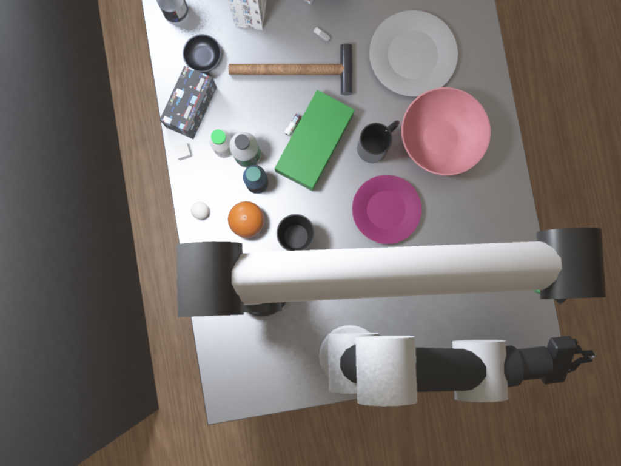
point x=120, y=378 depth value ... 192.9 centimetres
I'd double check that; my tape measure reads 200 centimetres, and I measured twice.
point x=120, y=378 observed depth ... 200 centimetres
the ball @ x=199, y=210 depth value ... 173.7 centimetres
